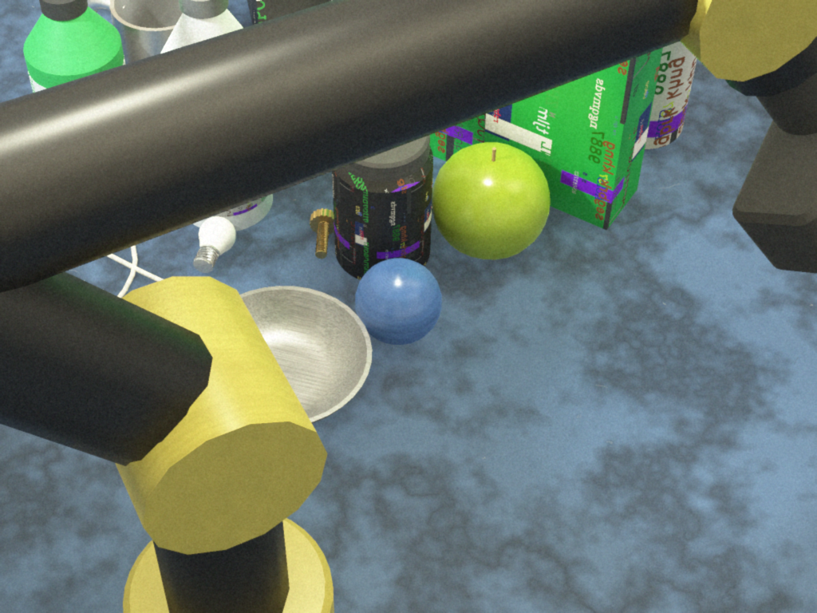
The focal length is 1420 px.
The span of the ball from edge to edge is 5.3 cm.
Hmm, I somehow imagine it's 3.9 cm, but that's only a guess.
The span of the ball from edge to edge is 5.3 cm.
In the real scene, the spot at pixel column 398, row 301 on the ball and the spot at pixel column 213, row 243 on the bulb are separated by 14.7 cm, point to point.
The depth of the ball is 86.4 cm.
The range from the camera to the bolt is 95.3 cm.
